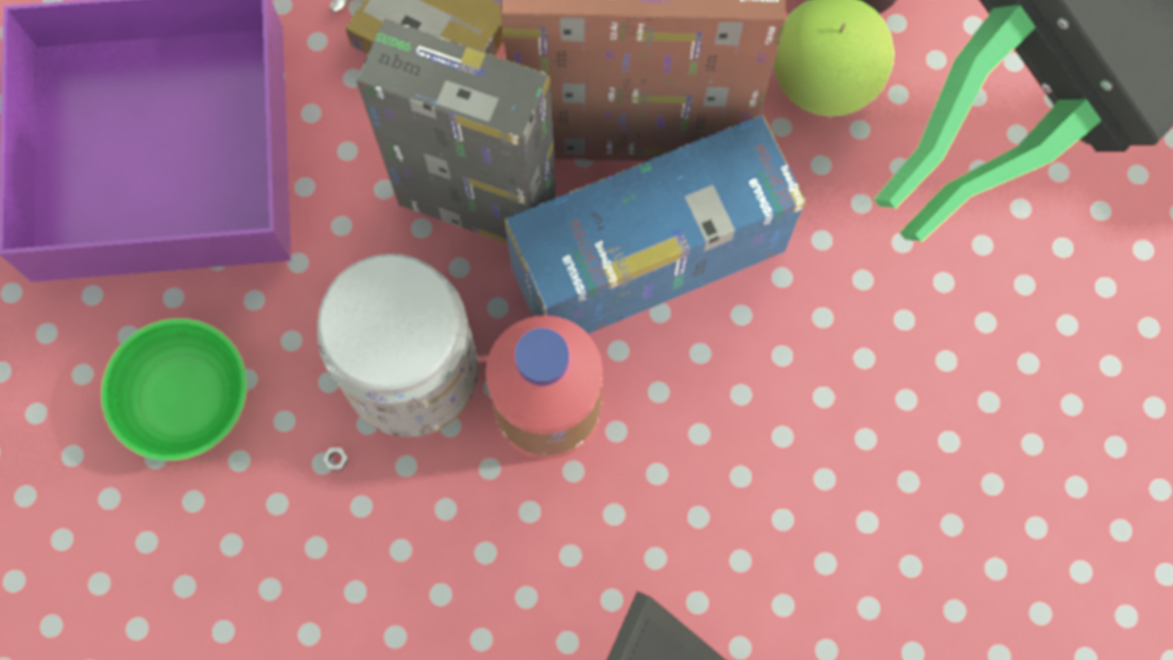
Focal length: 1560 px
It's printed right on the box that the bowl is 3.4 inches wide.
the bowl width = 3.4 inches
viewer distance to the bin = 40.3 inches
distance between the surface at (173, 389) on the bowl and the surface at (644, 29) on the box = 15 inches
